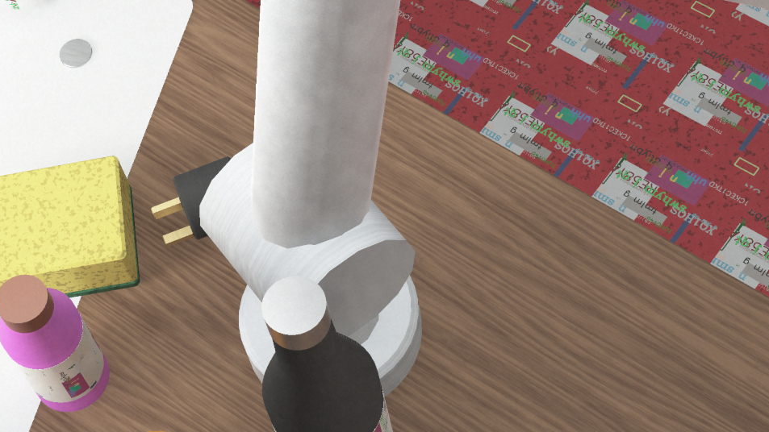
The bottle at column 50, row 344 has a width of 4.6 cm.
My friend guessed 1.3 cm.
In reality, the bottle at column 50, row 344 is 4.6 cm wide.
